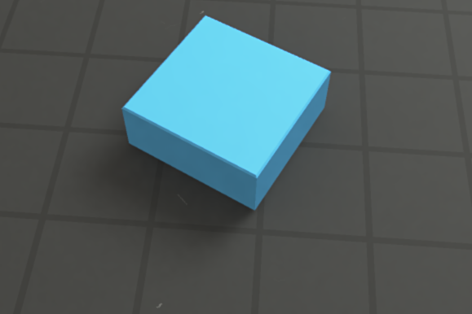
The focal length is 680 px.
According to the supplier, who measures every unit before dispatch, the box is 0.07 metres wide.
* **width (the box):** 0.07 metres
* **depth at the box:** 0.28 metres
